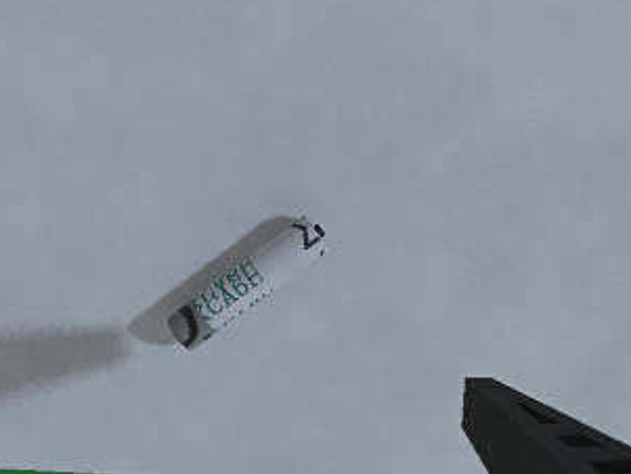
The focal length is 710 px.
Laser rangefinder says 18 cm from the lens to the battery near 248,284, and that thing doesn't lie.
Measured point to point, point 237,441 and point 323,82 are 10 cm apart.
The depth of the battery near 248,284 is 18 cm.
